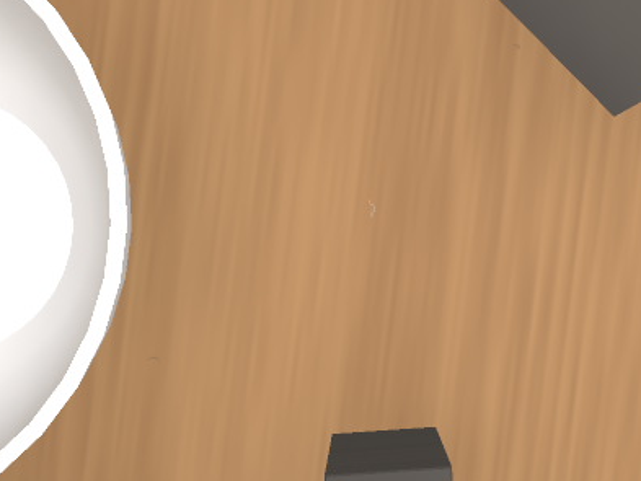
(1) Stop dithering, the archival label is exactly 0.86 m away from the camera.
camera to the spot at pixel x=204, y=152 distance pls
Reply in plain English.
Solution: 0.14 m or so.
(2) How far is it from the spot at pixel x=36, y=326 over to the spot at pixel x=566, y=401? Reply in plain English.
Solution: I'd say 0.14 m.
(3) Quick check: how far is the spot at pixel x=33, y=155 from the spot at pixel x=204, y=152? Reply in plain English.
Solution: It comes to 0.04 m.
